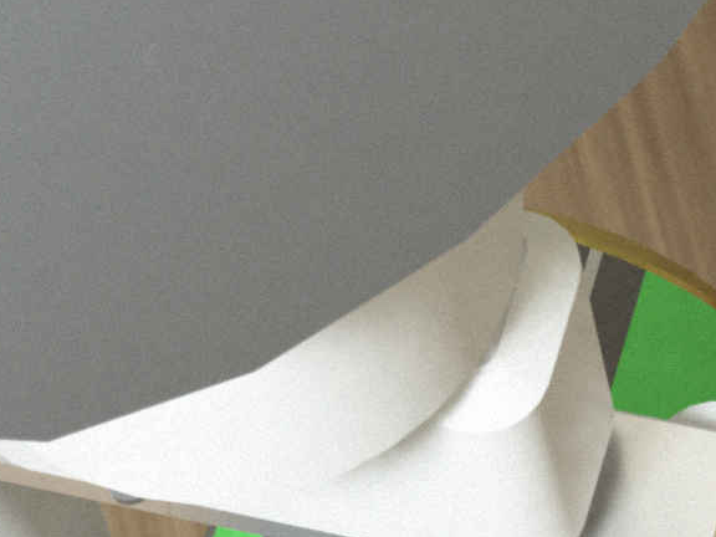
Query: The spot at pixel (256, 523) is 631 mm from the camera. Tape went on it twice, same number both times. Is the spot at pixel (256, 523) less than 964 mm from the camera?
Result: yes
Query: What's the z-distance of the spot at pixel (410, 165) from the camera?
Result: about 453 mm
